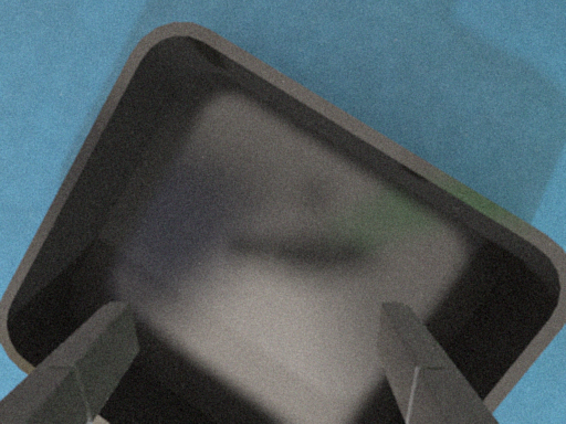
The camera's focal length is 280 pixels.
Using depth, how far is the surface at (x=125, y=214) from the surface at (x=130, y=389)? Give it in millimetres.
112 mm
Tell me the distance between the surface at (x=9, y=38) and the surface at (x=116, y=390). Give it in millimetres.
250 mm
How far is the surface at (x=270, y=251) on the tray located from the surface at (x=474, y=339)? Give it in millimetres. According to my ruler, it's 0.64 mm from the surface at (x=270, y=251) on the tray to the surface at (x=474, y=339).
That 0.64 mm doesn't fit this picture. I'd estimate 126 mm.
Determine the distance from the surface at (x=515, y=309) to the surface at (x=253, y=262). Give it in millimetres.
144 mm
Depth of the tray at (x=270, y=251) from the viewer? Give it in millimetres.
177 mm
